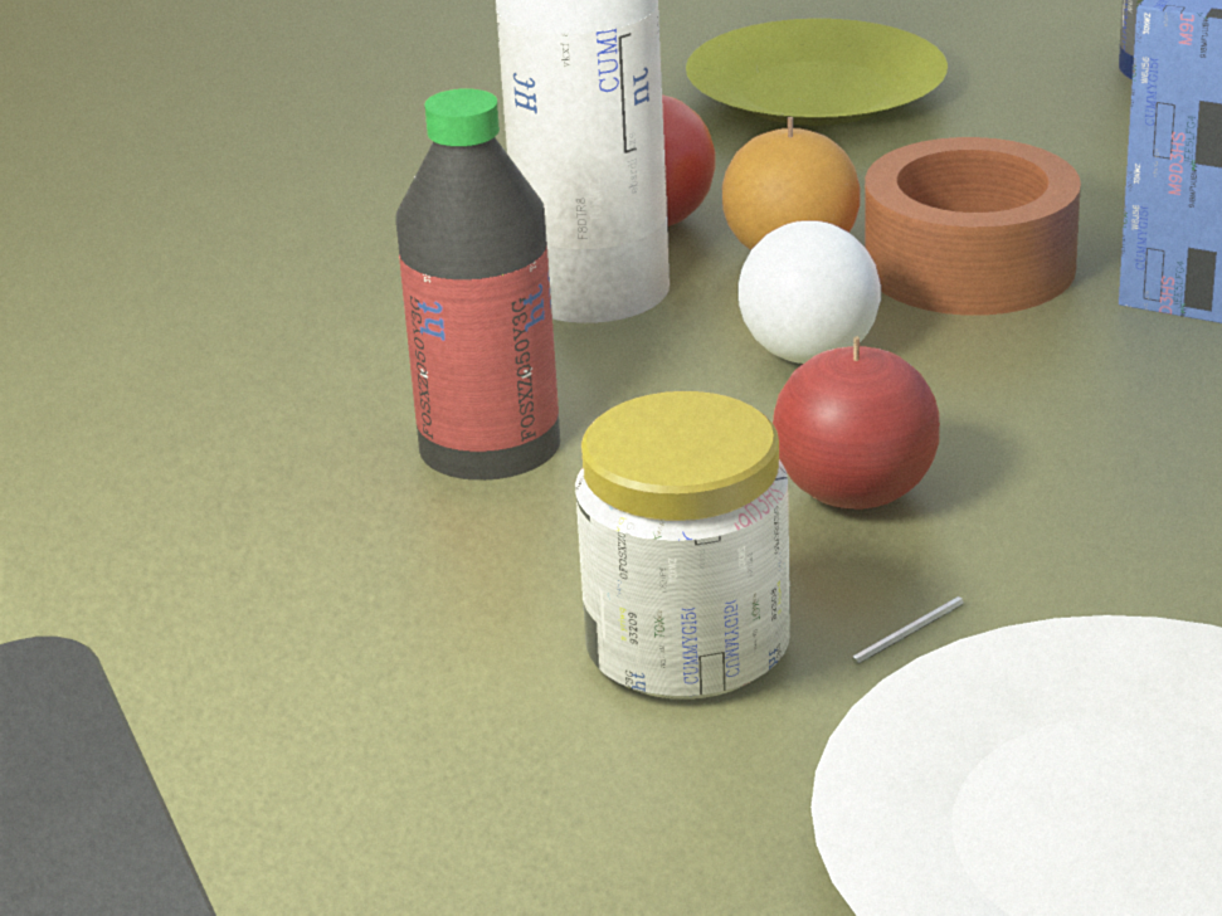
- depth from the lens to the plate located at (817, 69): 146.9 cm
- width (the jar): 7.7 cm
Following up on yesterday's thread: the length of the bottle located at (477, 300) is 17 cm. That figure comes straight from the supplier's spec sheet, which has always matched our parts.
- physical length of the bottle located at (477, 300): 17 cm
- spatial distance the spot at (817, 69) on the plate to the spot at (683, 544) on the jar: 63.2 cm
